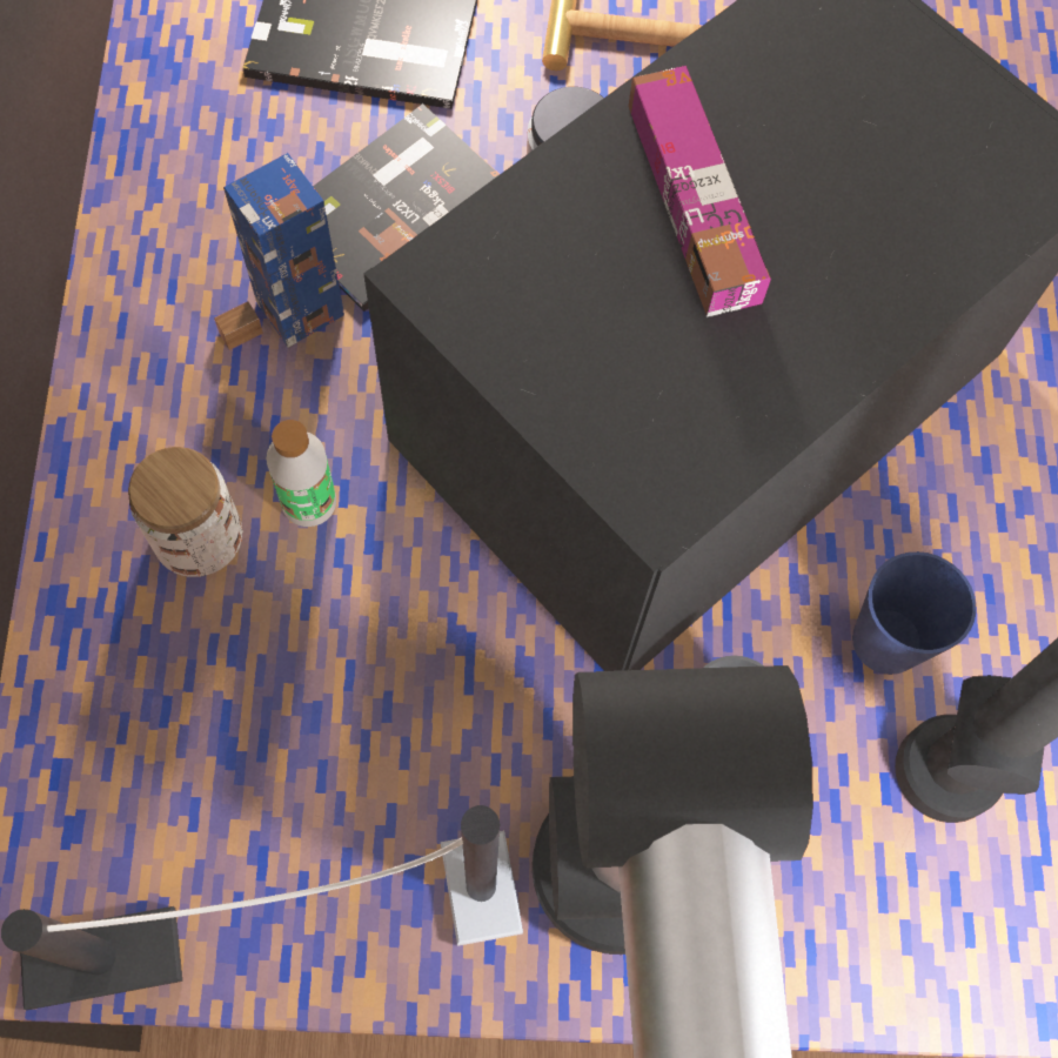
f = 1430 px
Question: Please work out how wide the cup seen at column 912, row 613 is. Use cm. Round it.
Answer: 11 centimetres.

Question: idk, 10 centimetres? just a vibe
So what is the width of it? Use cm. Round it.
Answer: 11 centimetres.

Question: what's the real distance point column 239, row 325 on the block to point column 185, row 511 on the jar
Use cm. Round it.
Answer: 25 centimetres.

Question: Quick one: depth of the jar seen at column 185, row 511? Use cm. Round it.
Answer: 121 centimetres.

